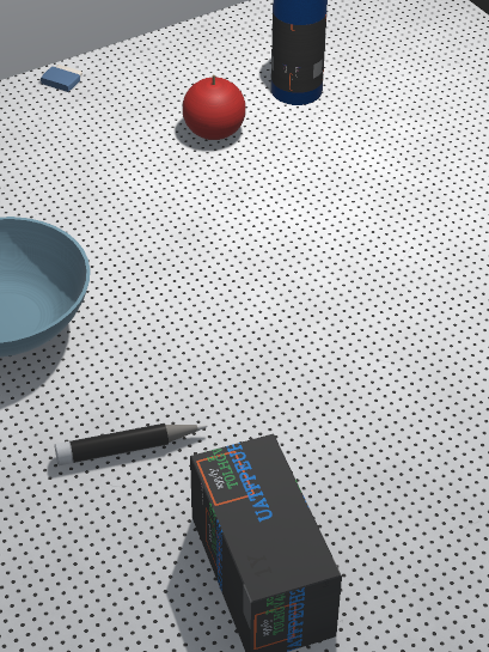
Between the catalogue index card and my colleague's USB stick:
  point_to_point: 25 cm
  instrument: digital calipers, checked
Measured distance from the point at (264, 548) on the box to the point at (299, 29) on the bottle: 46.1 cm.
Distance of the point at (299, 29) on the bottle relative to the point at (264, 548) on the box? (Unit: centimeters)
46.1 cm
